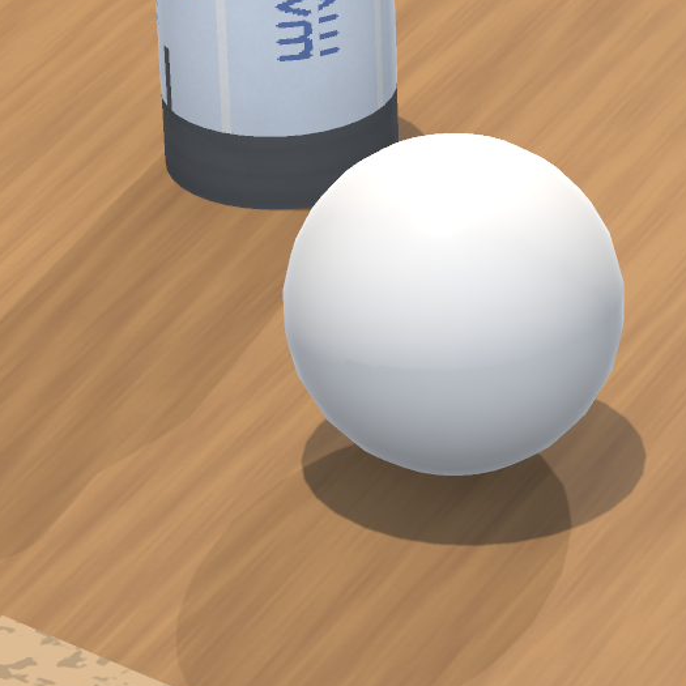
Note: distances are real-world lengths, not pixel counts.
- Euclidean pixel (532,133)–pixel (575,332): 0.145m
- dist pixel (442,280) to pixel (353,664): 0.065m
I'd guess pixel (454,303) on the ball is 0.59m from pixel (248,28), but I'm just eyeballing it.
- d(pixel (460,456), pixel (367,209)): 0.043m
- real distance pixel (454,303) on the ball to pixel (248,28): 0.123m
